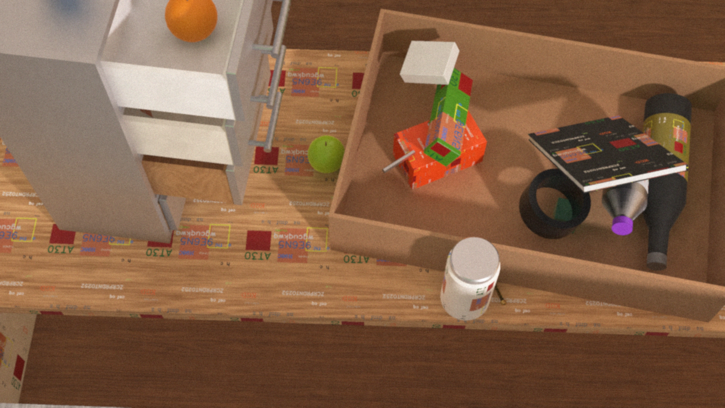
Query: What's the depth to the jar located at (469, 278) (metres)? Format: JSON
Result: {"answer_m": 1.34}
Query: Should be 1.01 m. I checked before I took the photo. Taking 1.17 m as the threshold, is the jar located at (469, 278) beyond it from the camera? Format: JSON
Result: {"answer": false}
